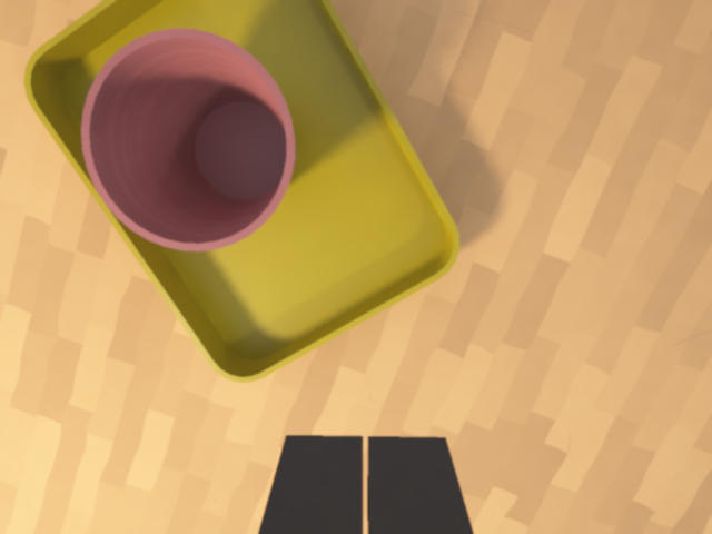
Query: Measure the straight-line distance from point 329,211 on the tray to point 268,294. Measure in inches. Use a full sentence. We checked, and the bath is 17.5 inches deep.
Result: Taking depth into account, point 329,211 on the tray and point 268,294 are 2.2 inches apart.
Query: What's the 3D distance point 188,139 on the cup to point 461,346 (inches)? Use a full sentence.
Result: The 3D distance between point 188,139 on the cup and point 461,346 comes to 7.1 inches.
